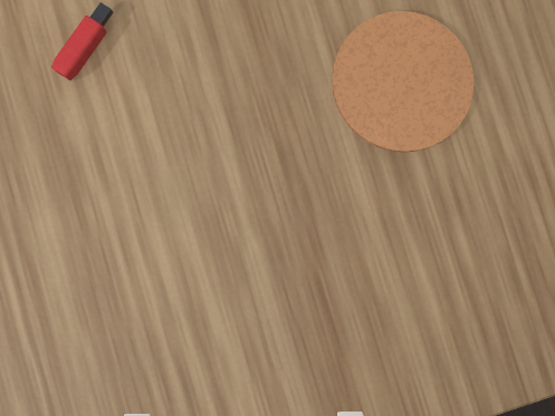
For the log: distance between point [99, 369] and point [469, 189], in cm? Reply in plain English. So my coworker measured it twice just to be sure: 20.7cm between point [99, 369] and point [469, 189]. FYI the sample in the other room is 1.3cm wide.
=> I get 20.7 centimeters.
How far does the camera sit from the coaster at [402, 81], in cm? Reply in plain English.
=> Depth: 28.4 centimeters.
